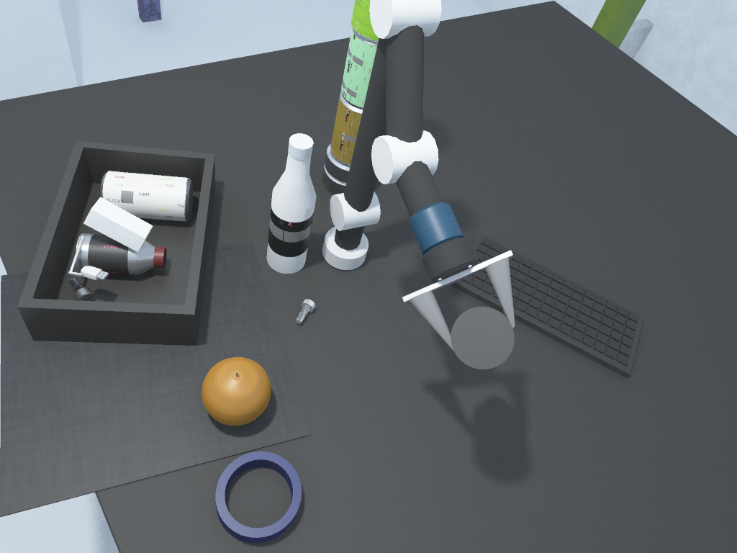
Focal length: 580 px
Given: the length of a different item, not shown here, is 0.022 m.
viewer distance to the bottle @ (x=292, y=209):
0.772 m
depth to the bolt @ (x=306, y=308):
0.83 m
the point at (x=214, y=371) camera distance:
0.684 m
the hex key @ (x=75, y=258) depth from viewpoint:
0.752 m
